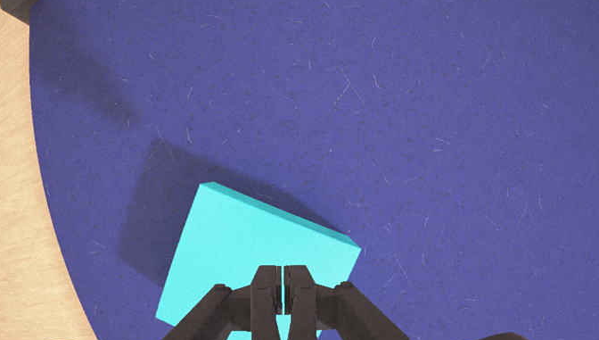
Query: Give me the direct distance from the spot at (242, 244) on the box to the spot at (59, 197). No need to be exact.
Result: 0.2 m
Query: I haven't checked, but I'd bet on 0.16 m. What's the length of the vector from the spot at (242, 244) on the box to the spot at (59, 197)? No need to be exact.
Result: 0.2 m
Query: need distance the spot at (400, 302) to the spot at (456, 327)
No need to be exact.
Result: 0.08 m
